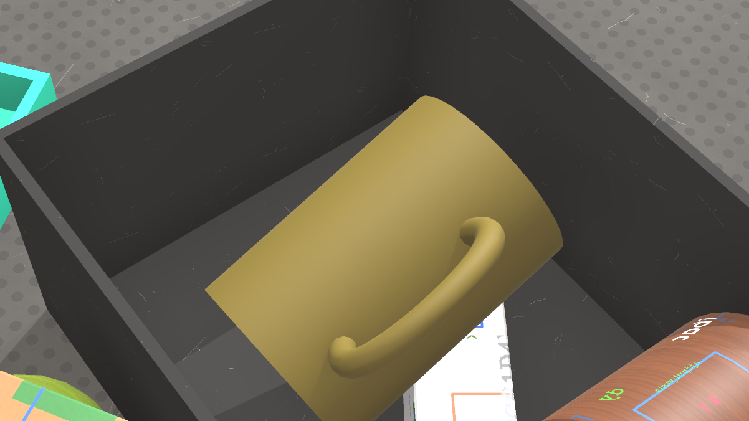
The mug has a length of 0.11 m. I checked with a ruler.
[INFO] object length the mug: 0.11 m
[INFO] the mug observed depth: 0.41 m
